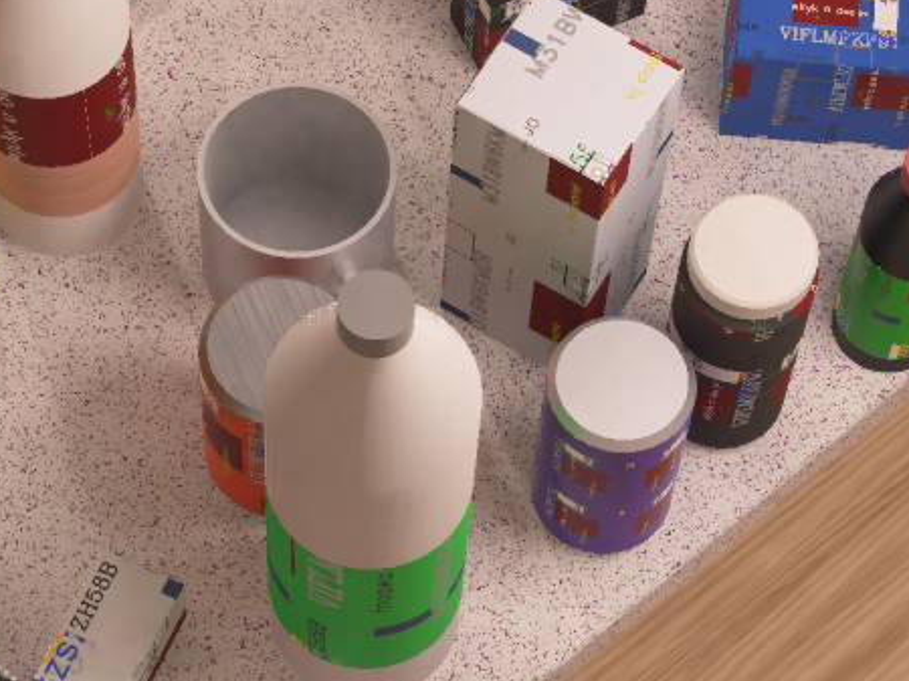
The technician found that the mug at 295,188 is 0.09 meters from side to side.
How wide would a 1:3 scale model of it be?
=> 0.03 meters
